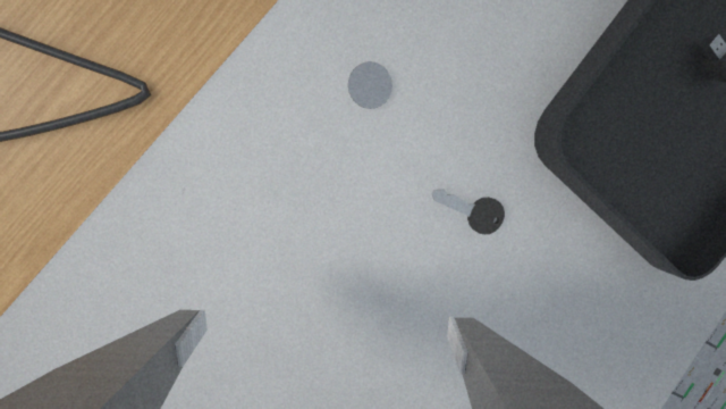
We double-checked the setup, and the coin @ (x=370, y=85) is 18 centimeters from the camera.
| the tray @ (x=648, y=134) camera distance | 22 centimeters. |
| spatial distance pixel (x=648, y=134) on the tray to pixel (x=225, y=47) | 24 centimeters. |
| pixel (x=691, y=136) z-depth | 23 centimeters. |
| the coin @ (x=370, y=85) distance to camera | 18 centimeters. |
